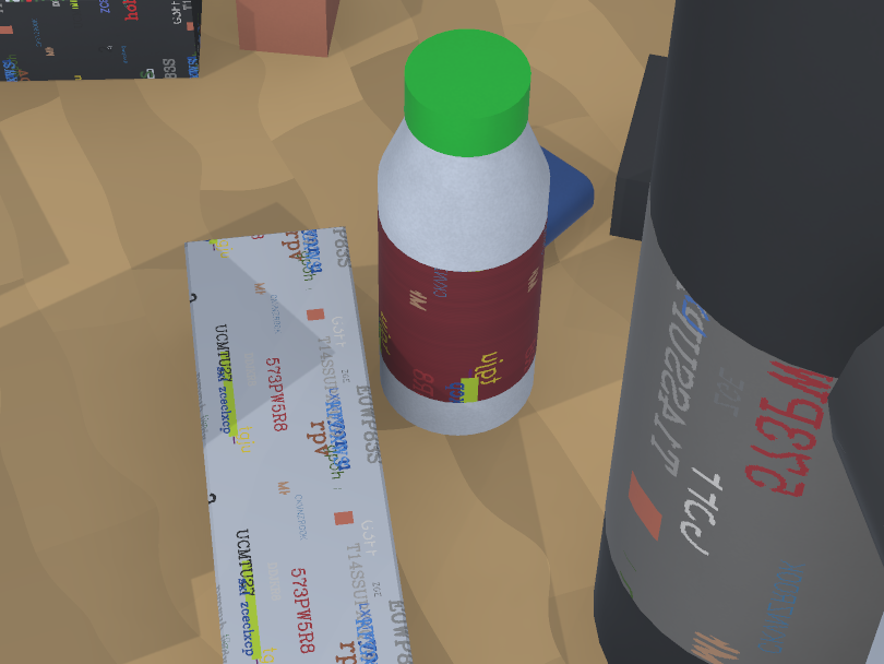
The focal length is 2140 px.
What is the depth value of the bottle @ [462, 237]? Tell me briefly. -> 520 millimeters or so.
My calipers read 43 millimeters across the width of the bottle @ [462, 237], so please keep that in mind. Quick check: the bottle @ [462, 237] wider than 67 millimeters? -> no
